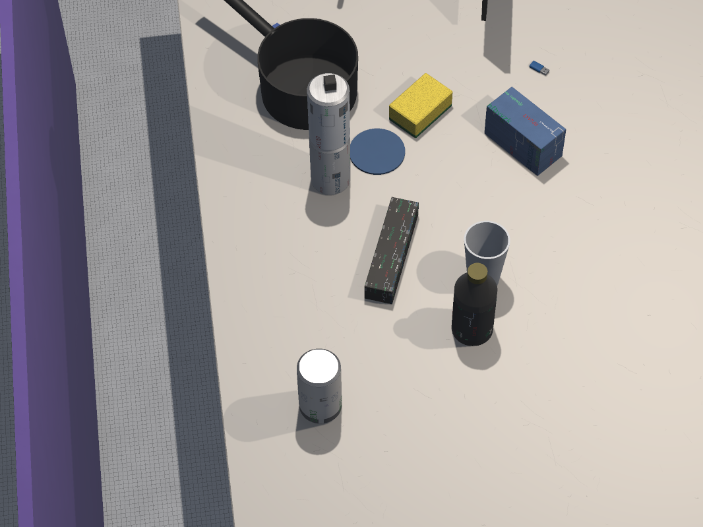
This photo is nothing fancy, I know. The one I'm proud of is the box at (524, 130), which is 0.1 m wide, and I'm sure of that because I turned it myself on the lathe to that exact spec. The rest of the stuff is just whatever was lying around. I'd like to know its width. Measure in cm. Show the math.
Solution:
Actual size ≈ 10.0 cm (from the question)
No estimate is needed, so the answer is 10.0 cm.
